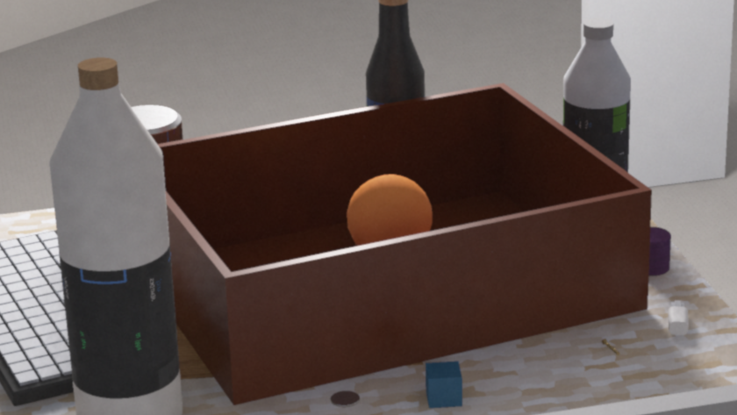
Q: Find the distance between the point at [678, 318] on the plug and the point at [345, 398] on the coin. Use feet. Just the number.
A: 1
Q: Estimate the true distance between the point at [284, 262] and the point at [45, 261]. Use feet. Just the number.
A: 1.1
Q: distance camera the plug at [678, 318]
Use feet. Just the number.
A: 5.6
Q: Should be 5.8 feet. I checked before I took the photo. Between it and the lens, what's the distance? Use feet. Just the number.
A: 5.8
